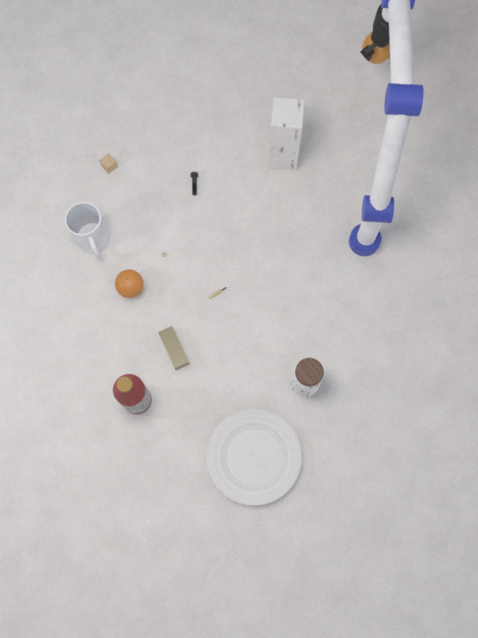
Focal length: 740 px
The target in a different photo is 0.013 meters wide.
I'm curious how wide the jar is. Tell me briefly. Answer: Around 0.06 meters across.
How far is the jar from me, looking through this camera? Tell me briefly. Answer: Estimated at 1.51 meters.
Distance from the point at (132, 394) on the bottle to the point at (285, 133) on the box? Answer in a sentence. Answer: My estimate is 0.65 meters.
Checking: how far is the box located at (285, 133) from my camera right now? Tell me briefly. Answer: 1.62 meters.
